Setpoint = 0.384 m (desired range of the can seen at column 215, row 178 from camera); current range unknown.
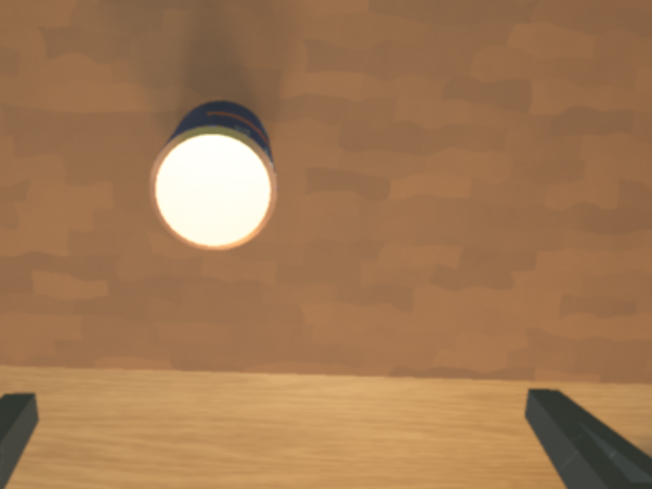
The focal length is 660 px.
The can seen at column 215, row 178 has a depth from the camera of 0.335 m.
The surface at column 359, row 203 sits 0.476 m from the camera.
